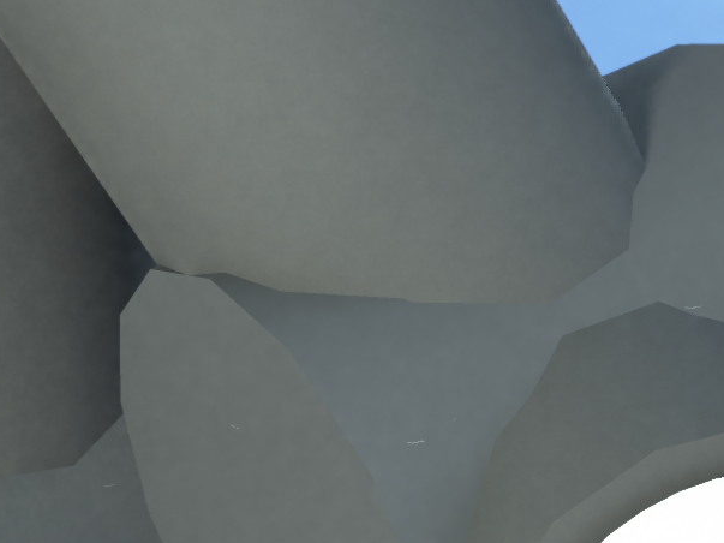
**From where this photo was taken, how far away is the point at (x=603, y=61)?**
268.1 cm

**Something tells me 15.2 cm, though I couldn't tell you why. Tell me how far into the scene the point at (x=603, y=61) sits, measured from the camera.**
268.1 cm

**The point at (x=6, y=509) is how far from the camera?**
47.6 cm

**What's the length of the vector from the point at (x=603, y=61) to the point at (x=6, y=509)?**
224.3 cm

